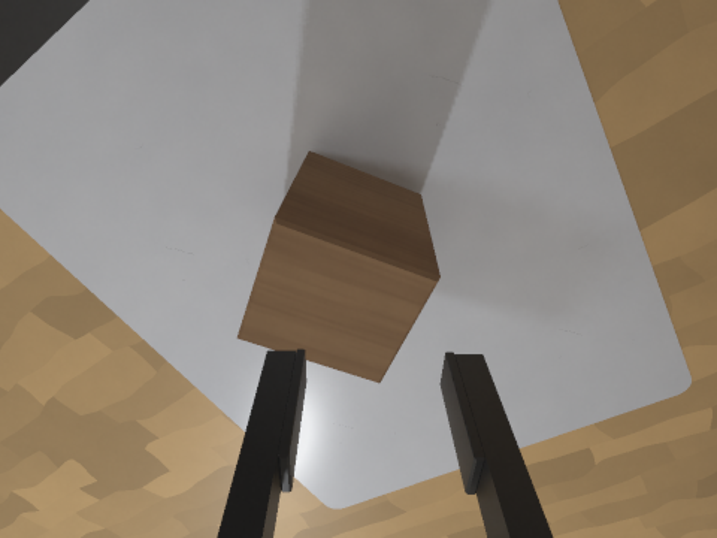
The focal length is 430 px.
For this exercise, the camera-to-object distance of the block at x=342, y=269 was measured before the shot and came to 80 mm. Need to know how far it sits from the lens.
80 mm
